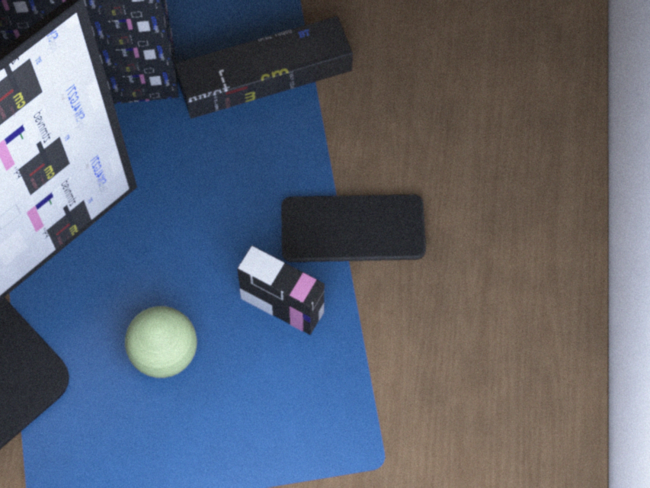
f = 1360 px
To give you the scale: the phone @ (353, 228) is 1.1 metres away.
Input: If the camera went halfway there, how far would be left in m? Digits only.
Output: 0.55
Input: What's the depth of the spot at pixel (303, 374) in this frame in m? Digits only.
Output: 1.06
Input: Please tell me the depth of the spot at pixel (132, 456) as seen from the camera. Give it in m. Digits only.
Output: 1.035
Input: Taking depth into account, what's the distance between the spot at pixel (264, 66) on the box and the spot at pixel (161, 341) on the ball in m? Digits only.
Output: 0.259
